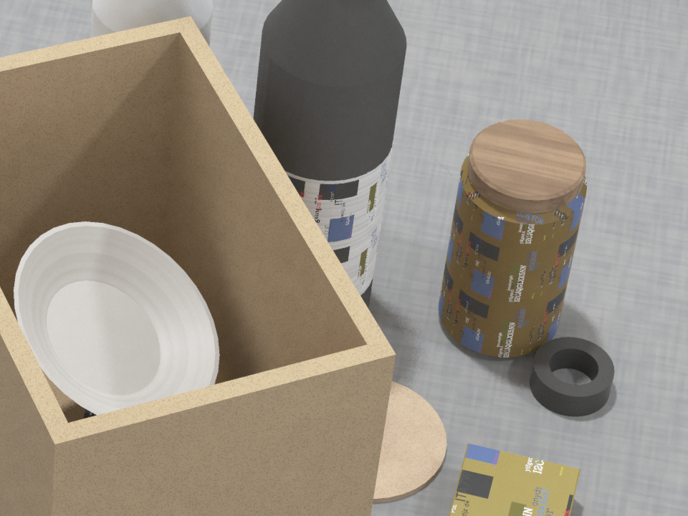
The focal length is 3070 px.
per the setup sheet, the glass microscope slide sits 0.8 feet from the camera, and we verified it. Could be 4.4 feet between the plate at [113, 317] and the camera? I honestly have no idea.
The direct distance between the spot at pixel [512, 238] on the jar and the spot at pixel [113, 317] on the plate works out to 0.8 feet.
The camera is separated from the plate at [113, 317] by 6.1 feet.
